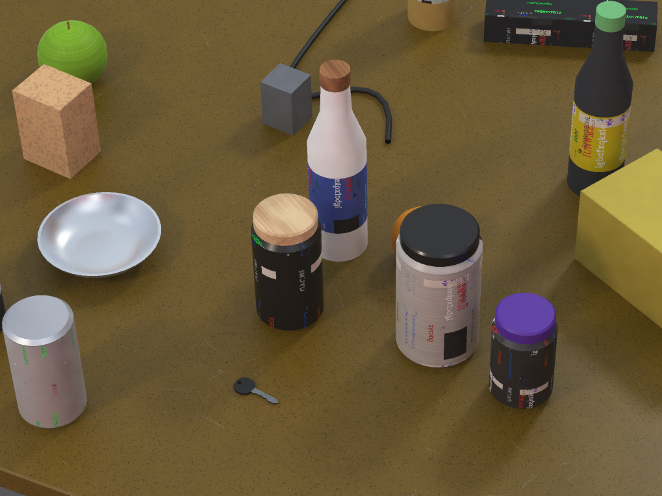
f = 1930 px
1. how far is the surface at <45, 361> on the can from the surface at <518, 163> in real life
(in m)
0.61
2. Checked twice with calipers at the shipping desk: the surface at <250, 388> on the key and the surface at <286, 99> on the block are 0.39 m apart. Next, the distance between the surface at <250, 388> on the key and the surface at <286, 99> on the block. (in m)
0.39
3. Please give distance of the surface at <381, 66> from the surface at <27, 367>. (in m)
0.65
